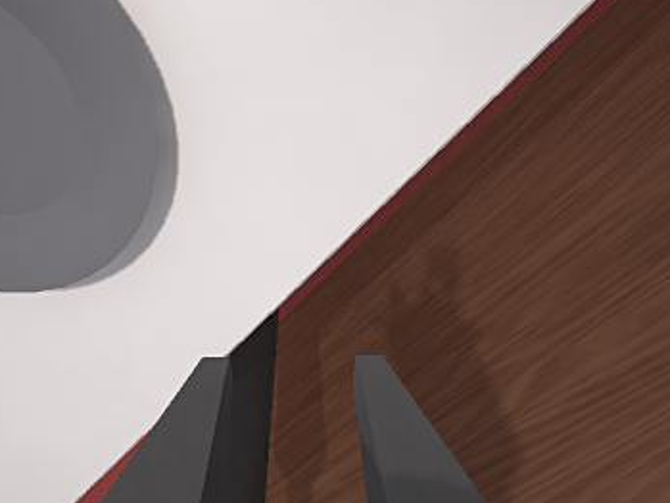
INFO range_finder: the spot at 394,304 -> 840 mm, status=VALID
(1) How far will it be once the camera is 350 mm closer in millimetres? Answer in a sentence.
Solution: Going by the figure you gave, it's 490 mm.
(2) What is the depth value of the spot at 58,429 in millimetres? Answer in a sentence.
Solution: The camera is 265 mm from the spot at 58,429.
